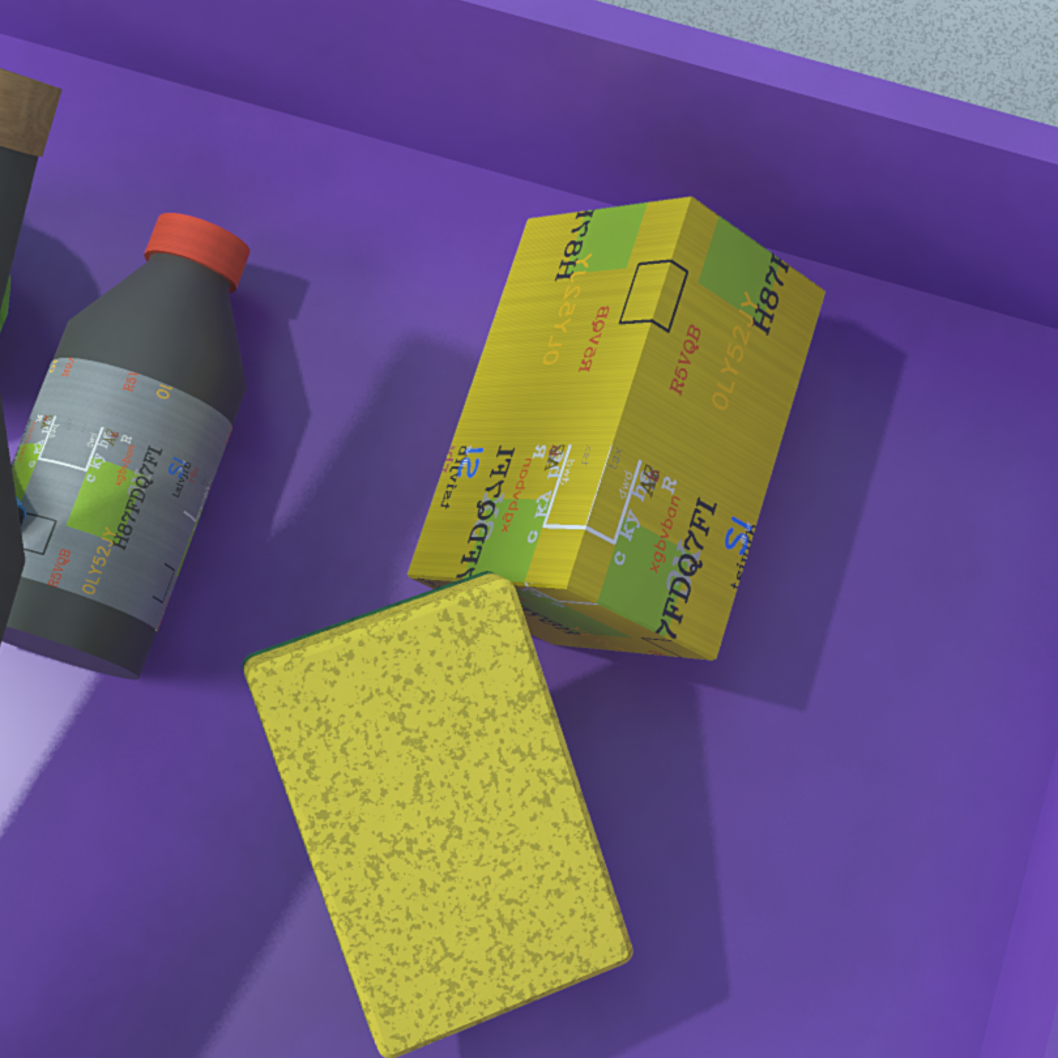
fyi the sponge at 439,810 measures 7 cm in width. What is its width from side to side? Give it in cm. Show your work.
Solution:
Actual size = 7.0 cm (your figure)
So the width is 7.0 cm.
